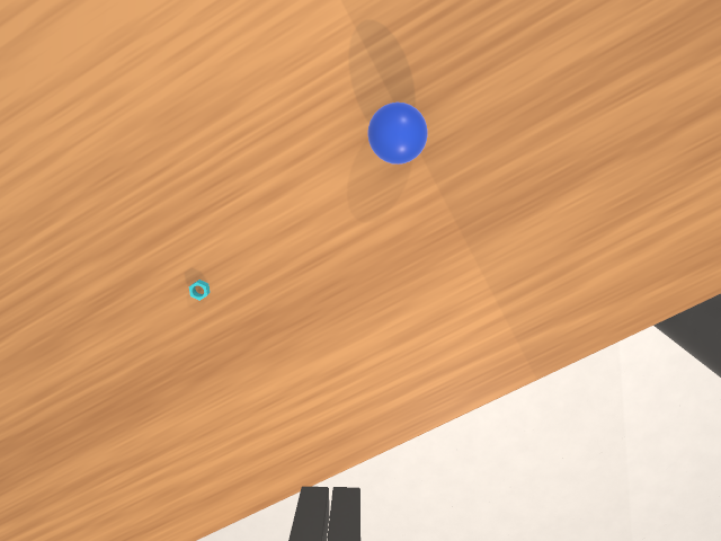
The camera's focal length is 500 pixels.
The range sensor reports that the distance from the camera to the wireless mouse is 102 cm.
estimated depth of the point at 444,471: 150 cm
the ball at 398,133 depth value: 31 cm
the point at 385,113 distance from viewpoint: 31 cm
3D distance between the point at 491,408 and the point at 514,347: 112 cm
